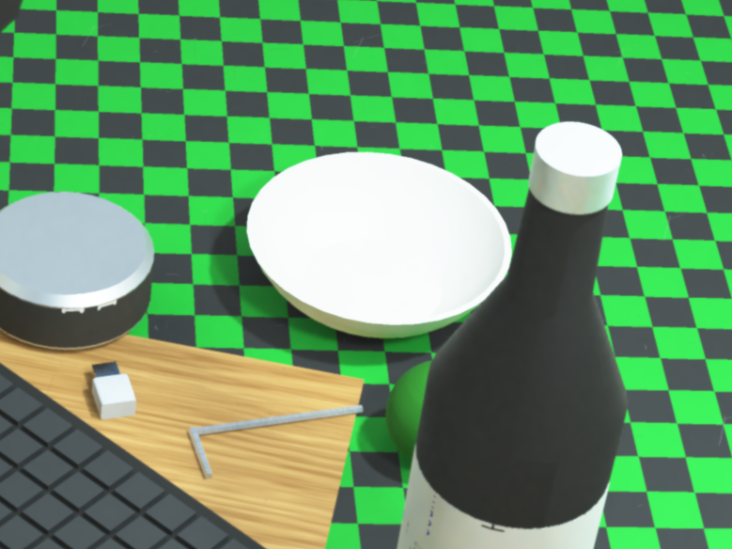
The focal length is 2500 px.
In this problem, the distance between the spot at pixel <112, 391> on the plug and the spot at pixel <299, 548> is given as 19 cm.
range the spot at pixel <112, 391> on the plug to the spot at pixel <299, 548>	19 cm
